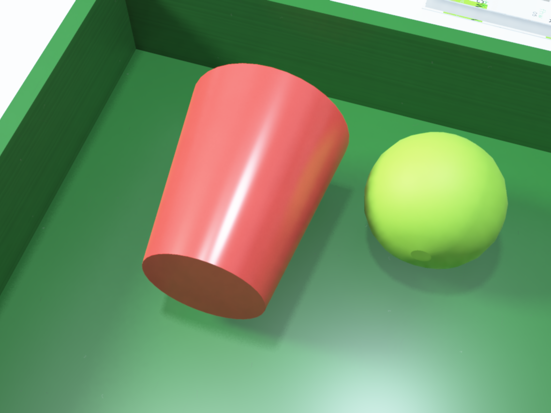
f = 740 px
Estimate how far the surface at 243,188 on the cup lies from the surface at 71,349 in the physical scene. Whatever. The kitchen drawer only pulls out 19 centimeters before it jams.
13.4 centimeters

